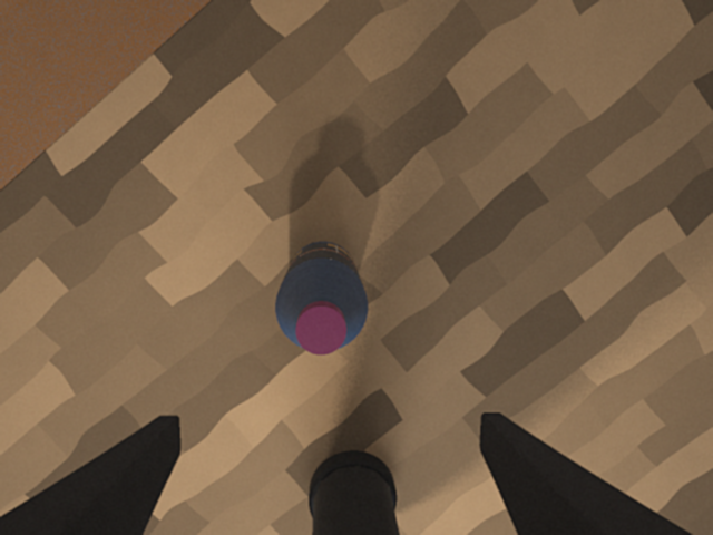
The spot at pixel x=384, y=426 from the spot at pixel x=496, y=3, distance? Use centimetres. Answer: 41.7 cm
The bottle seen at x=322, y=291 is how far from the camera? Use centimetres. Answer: 31.3 cm
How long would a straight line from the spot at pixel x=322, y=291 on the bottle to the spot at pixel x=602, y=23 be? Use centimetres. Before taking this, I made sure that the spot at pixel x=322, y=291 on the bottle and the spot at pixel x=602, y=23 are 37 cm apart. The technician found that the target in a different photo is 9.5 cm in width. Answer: 37 cm
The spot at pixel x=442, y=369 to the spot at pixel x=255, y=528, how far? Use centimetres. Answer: 25.8 cm
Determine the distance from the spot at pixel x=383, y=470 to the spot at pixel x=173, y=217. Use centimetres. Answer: 32.1 cm
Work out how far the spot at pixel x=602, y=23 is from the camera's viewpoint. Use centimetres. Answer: 44.8 cm
